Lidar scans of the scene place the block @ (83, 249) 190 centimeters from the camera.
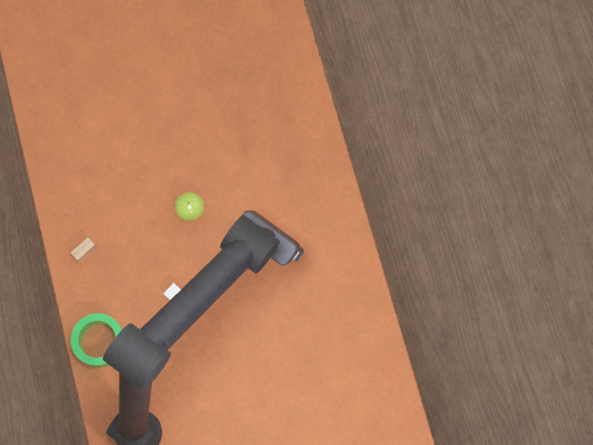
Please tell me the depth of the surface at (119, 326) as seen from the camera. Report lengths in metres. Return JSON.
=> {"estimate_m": 1.85}
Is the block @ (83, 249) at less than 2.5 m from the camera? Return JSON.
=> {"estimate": true}
